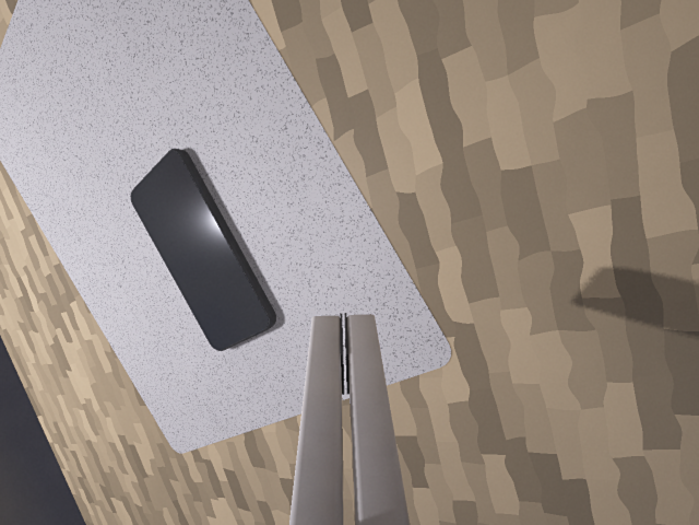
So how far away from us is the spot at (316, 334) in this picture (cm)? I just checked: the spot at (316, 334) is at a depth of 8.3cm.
8.3 centimeters
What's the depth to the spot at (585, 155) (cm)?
12.5 centimeters
